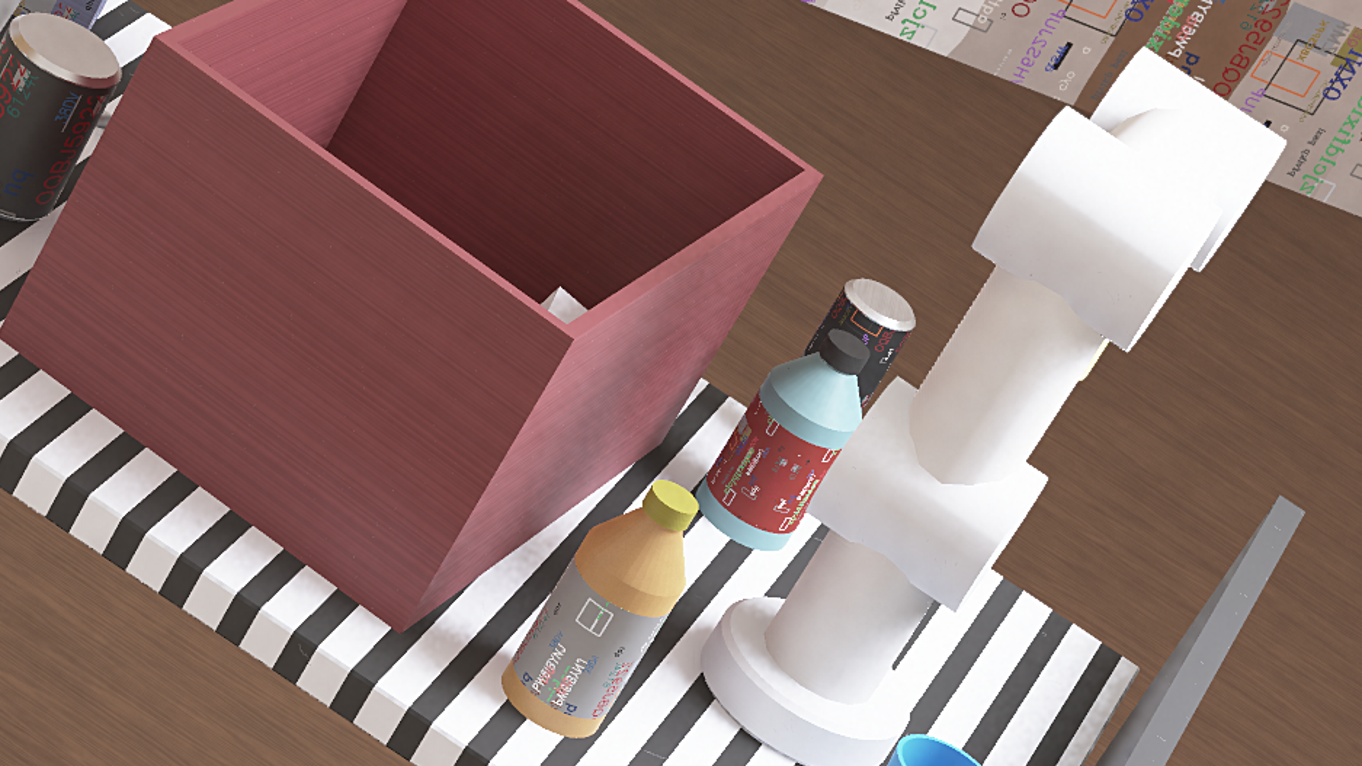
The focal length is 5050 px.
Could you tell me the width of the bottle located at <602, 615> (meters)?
Approximately 0.06 metres
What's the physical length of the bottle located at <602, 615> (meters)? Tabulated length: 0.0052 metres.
It looks closer to 0.16 metres, so I'd double-check that 0.0052 metres.
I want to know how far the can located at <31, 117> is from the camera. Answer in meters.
Approximately 3.04 metres
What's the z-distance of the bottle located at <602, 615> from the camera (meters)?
Approximately 2.88 metres
